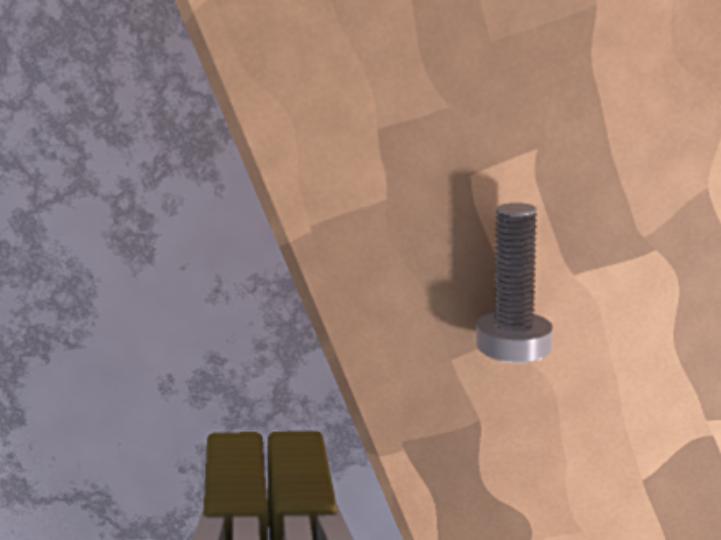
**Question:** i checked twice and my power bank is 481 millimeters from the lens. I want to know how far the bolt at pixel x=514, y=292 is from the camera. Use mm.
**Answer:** 125

